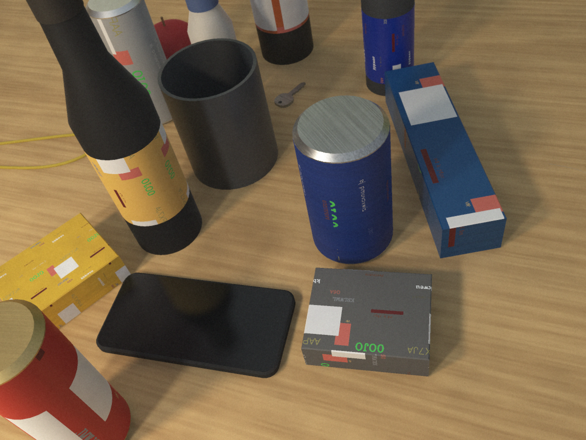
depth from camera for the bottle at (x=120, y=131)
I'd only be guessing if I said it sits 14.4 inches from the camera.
15.5 inches
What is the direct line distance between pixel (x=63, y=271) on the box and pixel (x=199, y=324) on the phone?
4.8 inches
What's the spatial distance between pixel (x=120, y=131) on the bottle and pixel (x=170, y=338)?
6.2 inches
